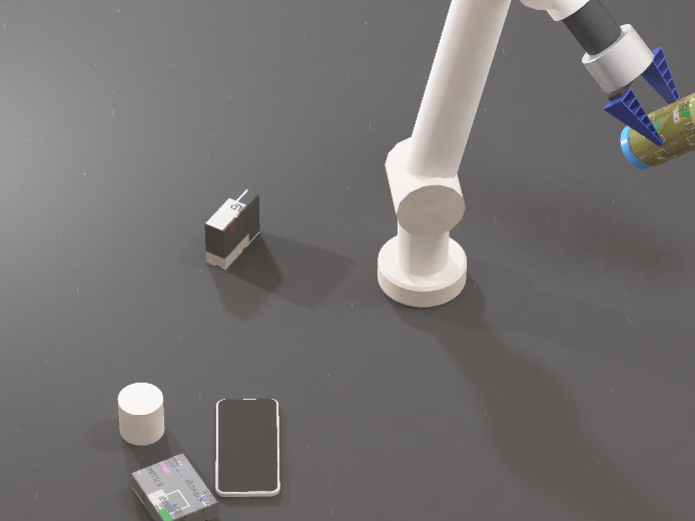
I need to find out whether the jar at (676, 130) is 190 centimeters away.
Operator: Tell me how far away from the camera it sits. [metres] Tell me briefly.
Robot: The range from the camera to the jar at (676, 130) is 3.51 meters.
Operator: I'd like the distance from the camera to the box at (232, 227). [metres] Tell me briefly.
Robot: Along the camera's viewing axis, the box at (232, 227) is 3.65 meters out.
